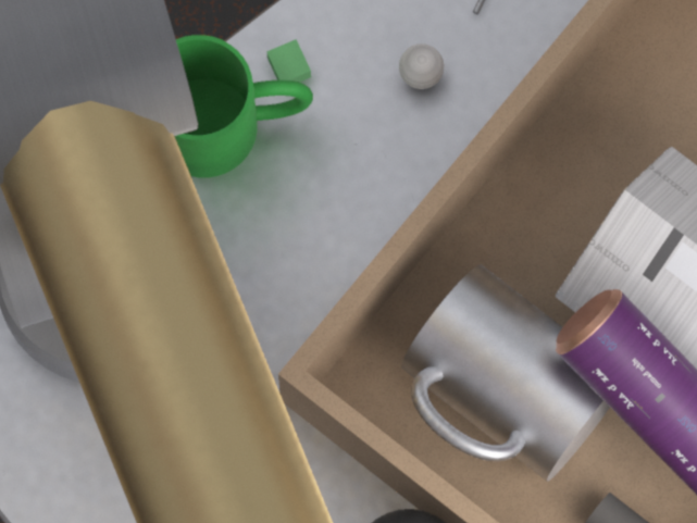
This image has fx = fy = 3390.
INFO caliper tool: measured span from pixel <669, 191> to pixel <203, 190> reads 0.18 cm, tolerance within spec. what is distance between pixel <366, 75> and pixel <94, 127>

~70 cm

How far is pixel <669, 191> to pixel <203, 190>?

About 31 cm, going by the photo. Is 0.18 cm a typo?

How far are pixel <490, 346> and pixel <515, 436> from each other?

~6 cm

